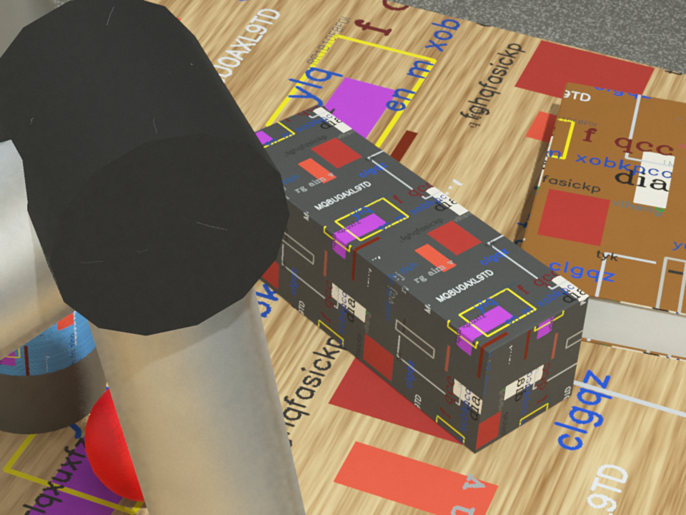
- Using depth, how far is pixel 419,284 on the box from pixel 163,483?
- About 33.3 centimetres
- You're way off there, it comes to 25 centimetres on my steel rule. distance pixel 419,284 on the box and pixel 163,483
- 25 centimetres
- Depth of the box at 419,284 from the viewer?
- About 69.6 centimetres
